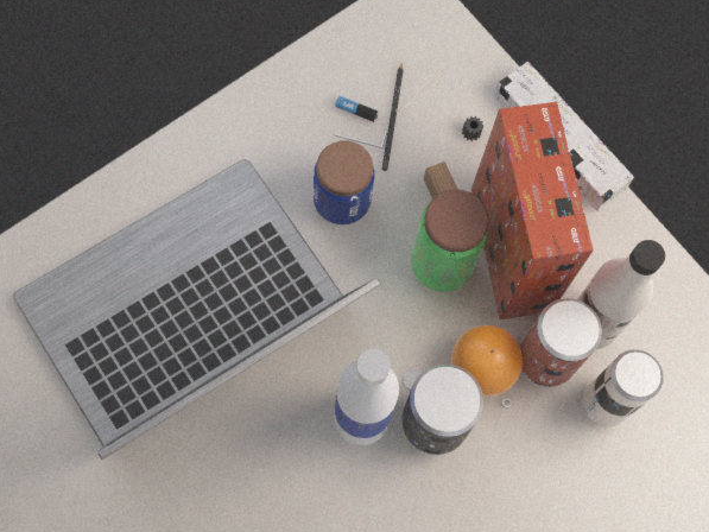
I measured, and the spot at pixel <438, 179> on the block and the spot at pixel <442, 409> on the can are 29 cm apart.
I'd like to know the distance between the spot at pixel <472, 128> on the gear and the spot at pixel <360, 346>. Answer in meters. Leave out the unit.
0.287
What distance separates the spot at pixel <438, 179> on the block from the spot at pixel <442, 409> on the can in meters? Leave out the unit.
0.29
